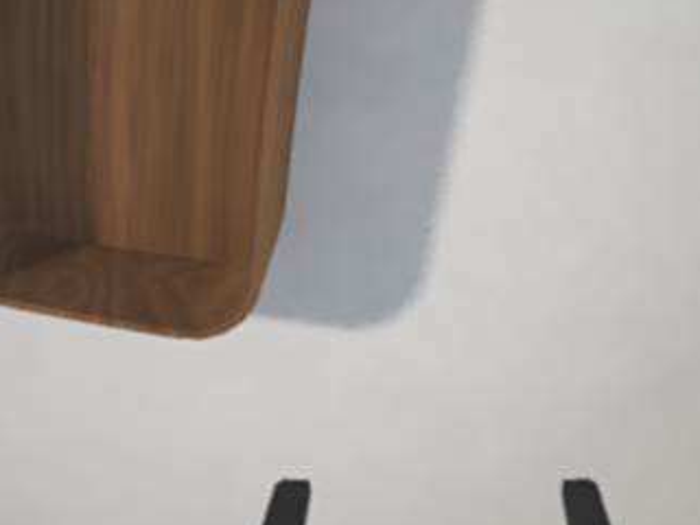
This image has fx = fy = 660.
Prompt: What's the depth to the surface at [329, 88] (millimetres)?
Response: Its depth is about 275 mm.

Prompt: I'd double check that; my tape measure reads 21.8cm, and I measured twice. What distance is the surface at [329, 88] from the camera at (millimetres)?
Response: The camera is 218 mm from the surface at [329, 88].

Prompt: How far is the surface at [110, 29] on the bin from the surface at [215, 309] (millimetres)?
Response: Straight line: 103 mm.

